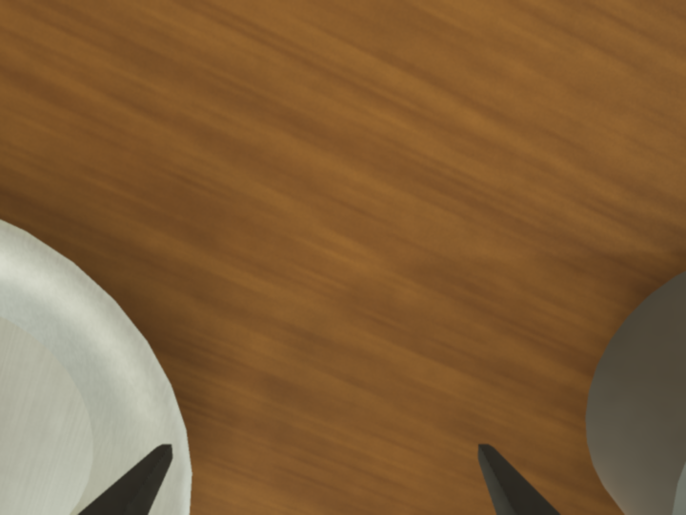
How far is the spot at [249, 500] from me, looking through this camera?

7.4 in

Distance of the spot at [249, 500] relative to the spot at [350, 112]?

5.2 in

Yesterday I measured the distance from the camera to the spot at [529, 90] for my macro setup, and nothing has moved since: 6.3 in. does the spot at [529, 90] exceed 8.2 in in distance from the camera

No

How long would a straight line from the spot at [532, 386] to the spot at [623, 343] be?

1.2 in

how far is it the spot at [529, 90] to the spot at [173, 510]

6.4 in

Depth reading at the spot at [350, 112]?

6.3 in

